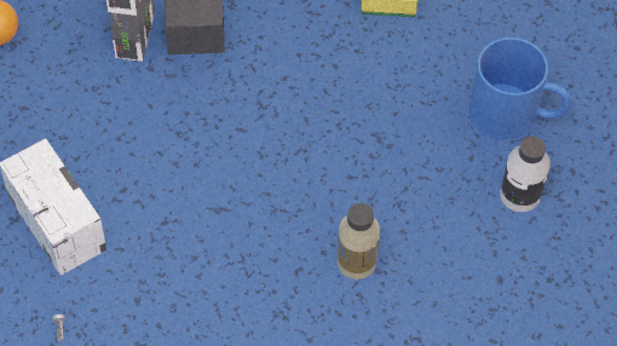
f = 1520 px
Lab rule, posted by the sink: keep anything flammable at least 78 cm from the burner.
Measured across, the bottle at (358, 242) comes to 4 cm.
